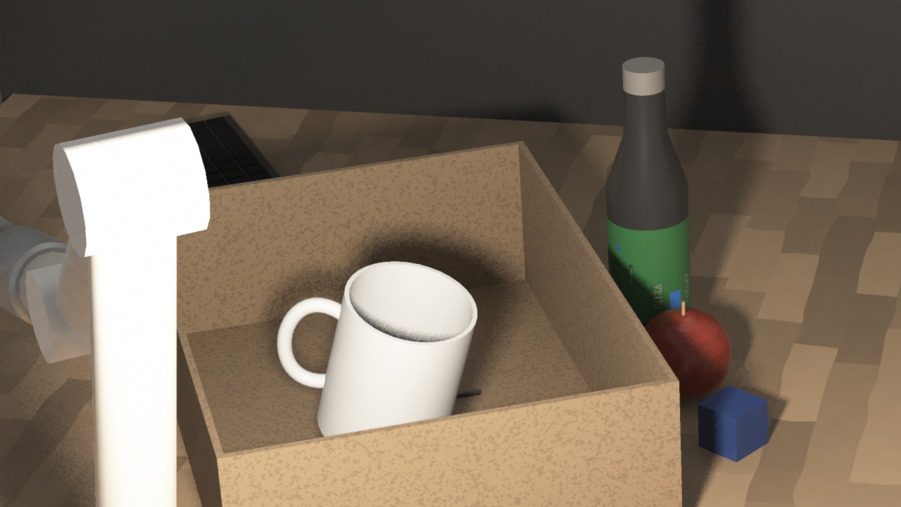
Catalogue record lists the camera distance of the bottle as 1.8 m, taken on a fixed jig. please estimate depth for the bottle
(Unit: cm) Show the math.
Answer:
Distance = 180.0 cm (from the question)
Answer: 180.0 cm
